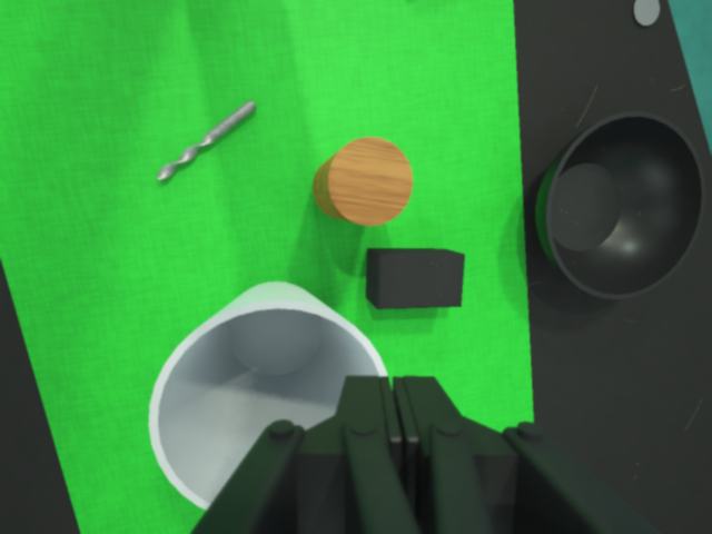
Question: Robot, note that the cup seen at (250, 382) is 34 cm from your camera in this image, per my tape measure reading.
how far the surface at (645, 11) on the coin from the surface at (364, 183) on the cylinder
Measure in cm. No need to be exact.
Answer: 36 cm

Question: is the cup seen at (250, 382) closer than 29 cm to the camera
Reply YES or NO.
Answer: NO

